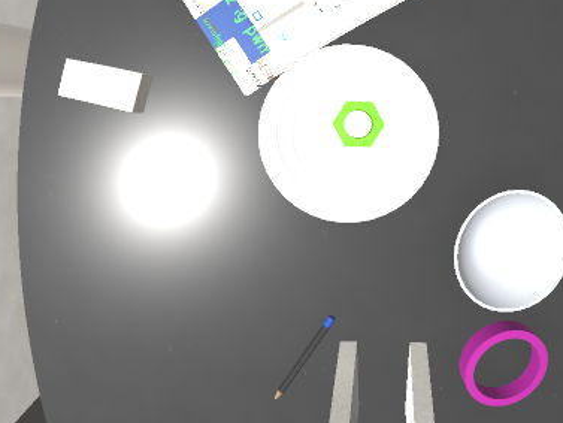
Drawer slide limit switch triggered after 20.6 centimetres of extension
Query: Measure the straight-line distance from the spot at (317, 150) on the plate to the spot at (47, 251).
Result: 32 centimetres.
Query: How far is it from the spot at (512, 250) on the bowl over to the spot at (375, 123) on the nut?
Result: 18.4 centimetres.
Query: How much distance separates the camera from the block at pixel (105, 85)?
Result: 38.2 centimetres.
